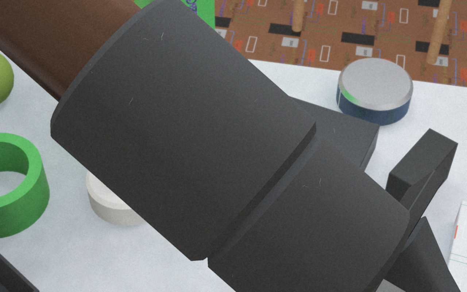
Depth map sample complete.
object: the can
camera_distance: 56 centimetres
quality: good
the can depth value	56 centimetres
